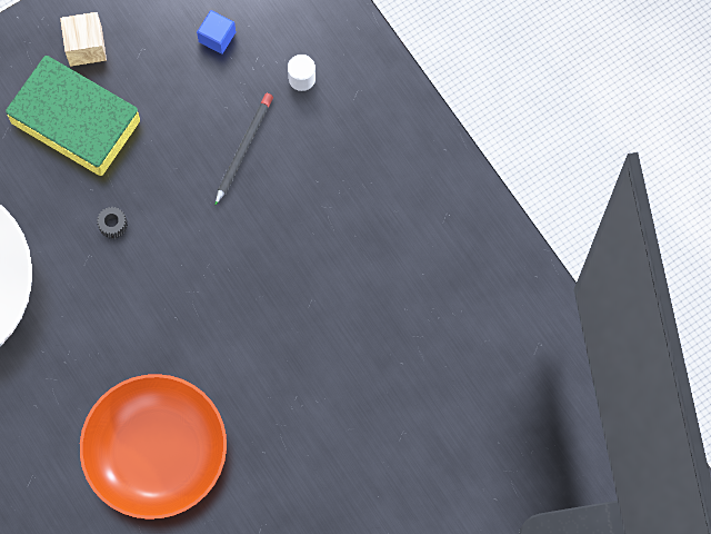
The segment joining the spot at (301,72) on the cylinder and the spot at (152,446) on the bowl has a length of 0.4 m.
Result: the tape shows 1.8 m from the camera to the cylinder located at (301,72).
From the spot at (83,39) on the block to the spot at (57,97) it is 0.06 m.
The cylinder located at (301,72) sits 1.8 m from the camera.
